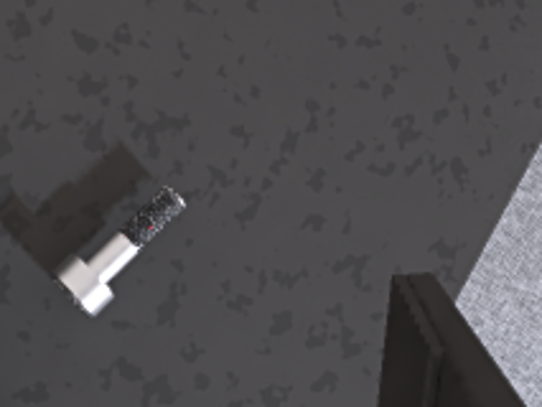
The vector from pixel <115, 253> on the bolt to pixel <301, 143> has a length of 46 mm.
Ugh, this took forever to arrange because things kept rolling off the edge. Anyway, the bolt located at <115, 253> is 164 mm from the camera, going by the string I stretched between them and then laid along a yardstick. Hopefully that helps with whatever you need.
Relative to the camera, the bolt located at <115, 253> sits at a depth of 164 mm.
